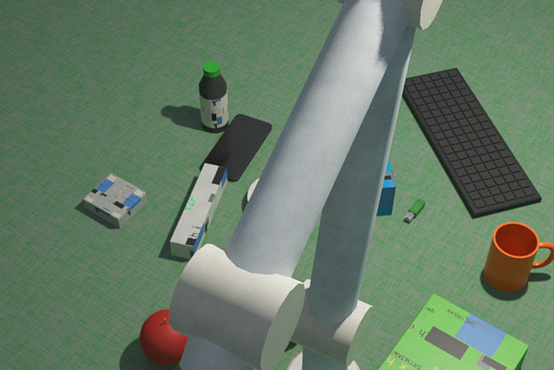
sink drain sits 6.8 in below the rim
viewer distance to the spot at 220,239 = 62.1 in
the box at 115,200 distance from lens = 63 in
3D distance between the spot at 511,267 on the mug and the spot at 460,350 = 7 in
